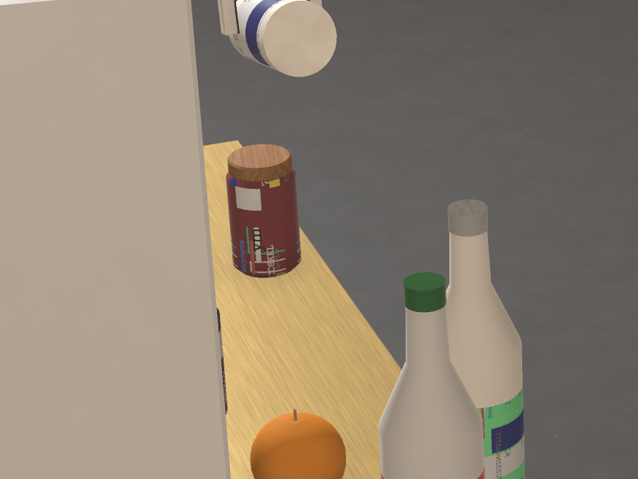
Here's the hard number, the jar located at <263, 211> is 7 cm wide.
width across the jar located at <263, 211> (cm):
7
